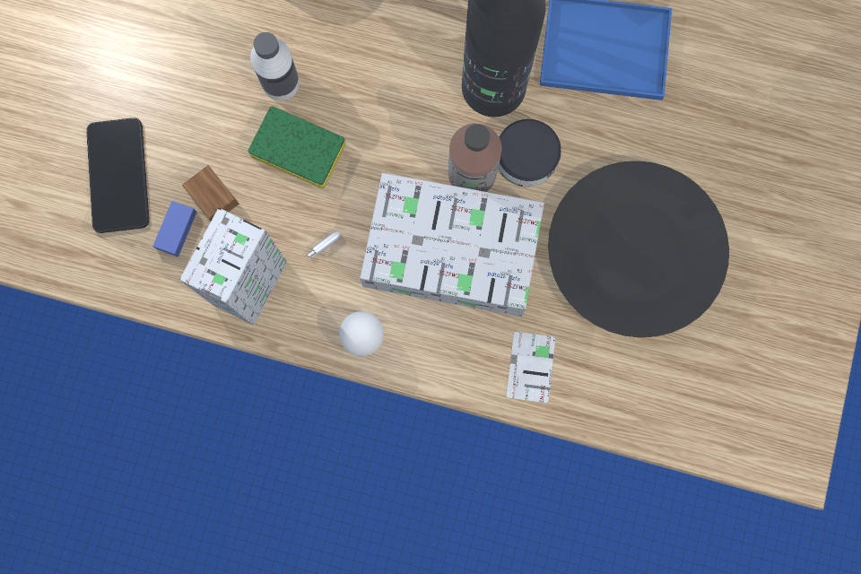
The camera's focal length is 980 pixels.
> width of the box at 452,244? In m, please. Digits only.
0.15
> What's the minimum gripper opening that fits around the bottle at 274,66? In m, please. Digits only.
0.05
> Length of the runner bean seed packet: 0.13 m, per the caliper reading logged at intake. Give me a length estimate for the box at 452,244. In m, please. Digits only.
0.21
